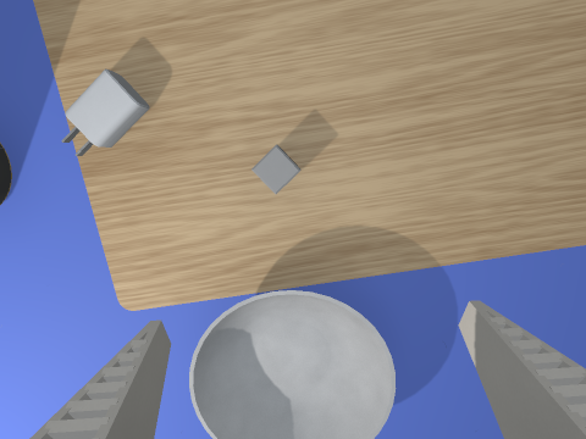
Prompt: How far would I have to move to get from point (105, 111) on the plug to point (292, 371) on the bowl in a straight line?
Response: approx 9.6 inches

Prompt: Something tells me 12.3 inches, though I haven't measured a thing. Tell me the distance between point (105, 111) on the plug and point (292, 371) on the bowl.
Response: approx 9.6 inches

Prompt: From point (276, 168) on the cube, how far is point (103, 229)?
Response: Around 5.9 inches, point to point.

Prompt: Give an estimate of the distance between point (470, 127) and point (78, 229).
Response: Straight line: 12.2 inches.

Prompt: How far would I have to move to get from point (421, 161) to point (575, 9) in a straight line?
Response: ~5.5 inches

